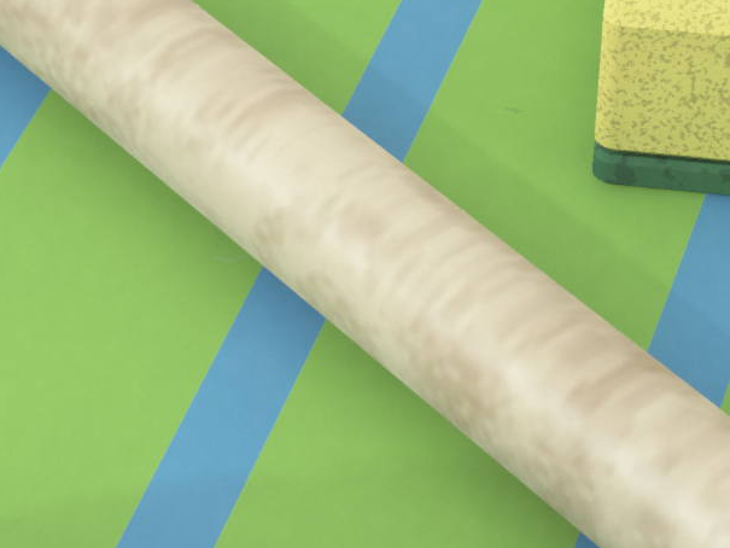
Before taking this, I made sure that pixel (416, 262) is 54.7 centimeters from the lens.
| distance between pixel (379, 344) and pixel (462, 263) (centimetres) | 2.2 |
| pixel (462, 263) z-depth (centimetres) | 54.5 |
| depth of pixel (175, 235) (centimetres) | 59.9 |
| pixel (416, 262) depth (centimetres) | 54.7 |
